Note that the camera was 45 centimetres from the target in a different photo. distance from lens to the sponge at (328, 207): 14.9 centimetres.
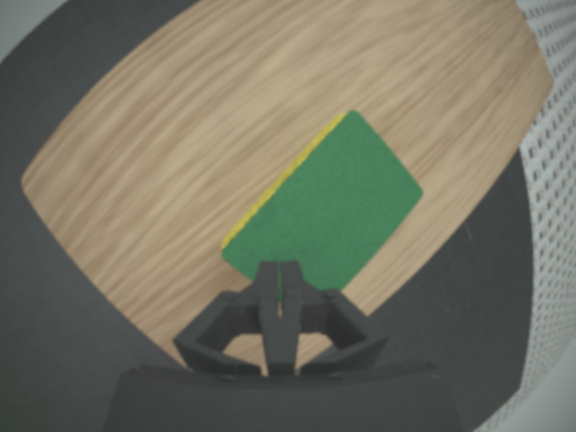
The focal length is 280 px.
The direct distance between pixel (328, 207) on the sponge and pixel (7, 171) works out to 23.7 centimetres.
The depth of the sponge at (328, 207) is 14.9 centimetres.
